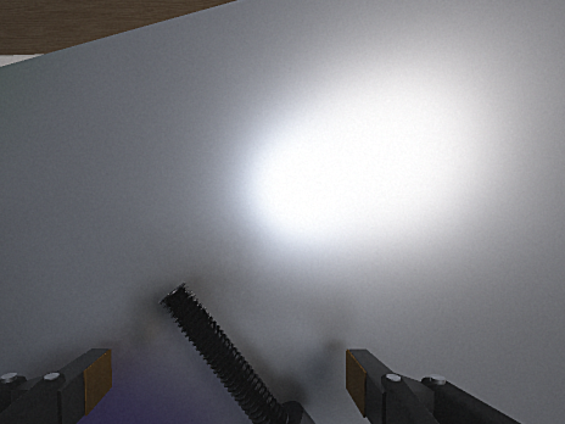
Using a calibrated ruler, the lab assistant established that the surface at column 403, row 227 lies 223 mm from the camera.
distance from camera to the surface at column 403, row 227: 223 mm
